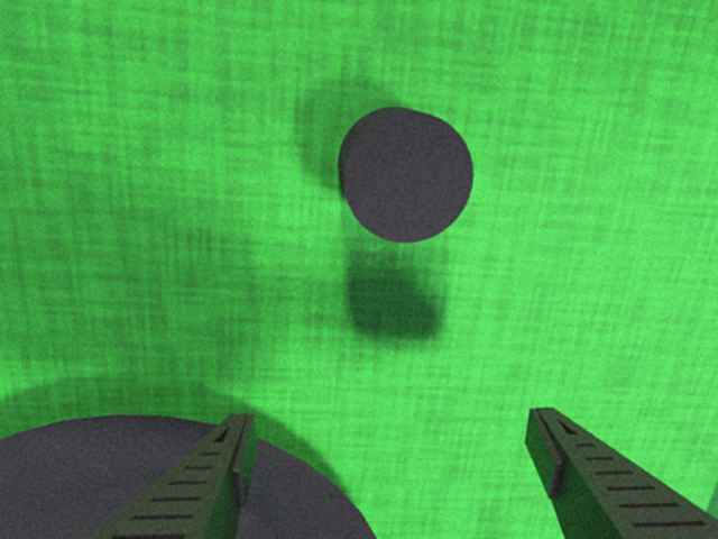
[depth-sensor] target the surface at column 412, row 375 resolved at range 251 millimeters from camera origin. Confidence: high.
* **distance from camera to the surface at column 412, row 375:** 251 millimeters
